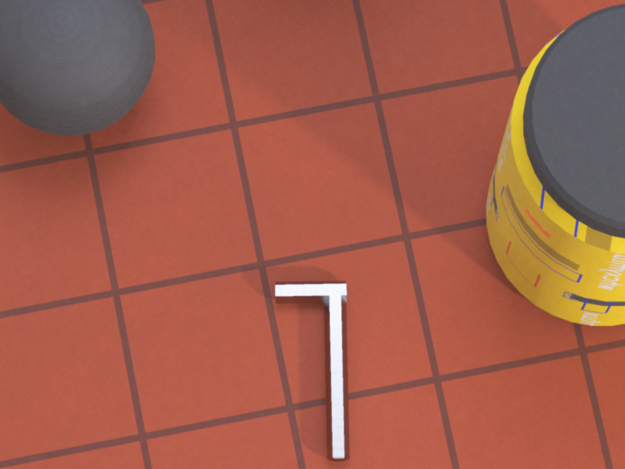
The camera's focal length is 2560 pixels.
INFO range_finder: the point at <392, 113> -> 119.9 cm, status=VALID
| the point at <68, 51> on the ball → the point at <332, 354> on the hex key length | 18.2 cm |
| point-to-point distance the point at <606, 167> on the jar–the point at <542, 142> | 2.7 cm |
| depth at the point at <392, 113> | 119.9 cm |
